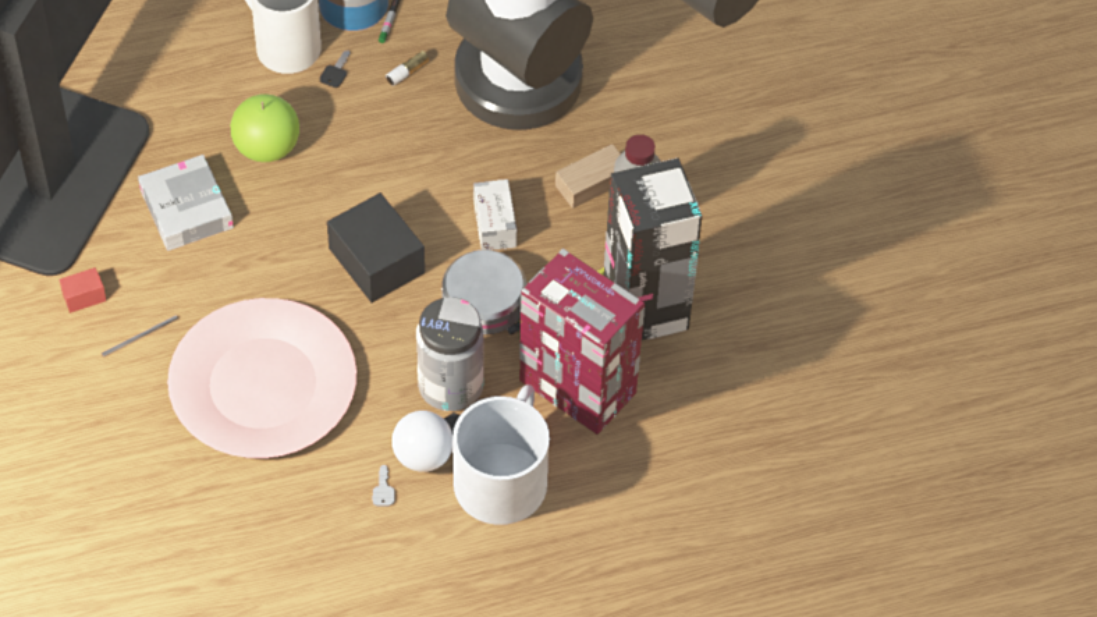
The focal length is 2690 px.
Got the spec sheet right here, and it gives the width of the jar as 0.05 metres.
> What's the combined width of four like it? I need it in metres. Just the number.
0.2
